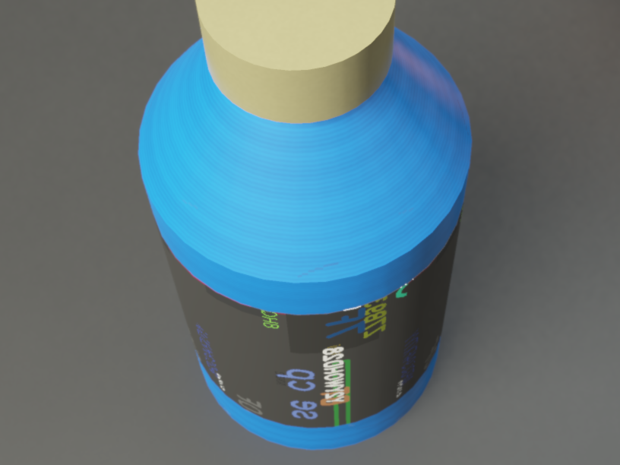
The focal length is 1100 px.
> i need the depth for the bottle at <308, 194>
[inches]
About 7 in.
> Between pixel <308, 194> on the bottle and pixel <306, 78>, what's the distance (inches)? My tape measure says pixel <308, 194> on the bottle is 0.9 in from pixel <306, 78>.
It's 0.9 in.
